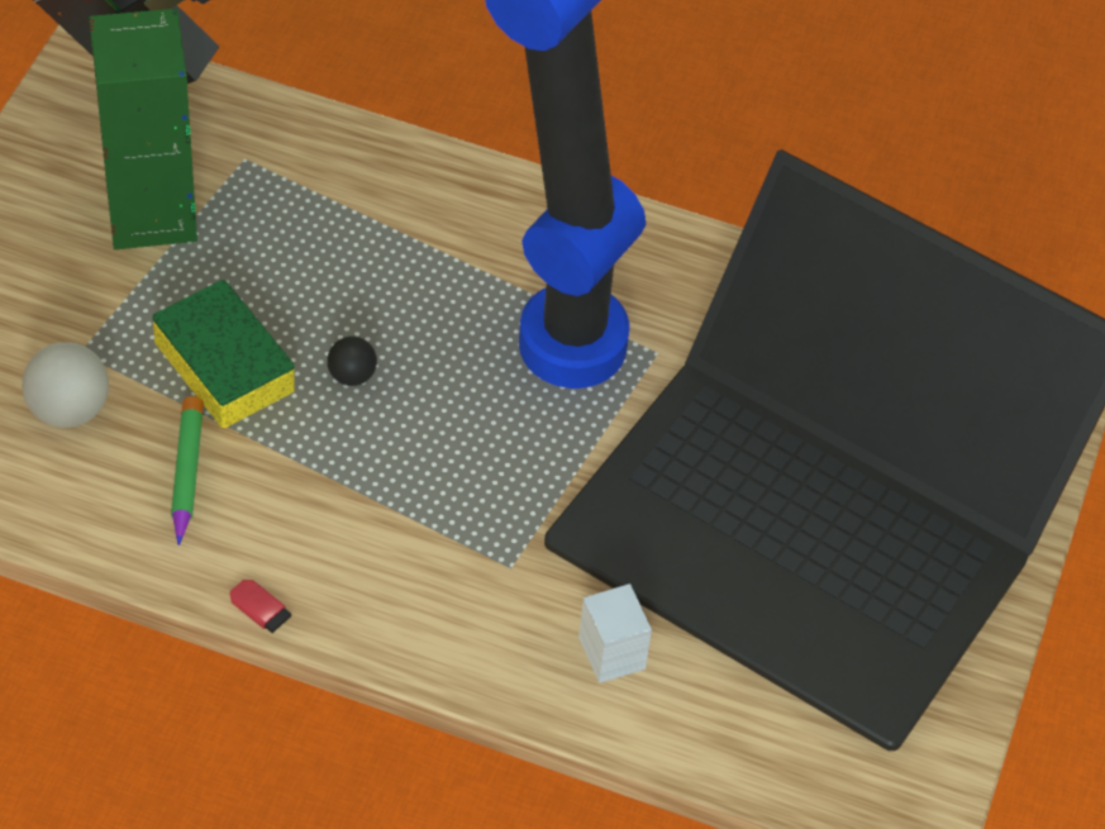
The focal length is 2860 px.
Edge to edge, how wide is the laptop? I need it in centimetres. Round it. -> 31
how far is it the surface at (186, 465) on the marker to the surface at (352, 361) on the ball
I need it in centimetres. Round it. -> 15
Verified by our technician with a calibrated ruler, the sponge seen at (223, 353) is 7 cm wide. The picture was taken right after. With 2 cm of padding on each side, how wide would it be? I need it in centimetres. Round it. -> 11
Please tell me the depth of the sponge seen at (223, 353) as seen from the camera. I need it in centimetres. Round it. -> 210
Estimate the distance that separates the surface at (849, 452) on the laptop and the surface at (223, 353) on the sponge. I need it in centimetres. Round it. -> 47
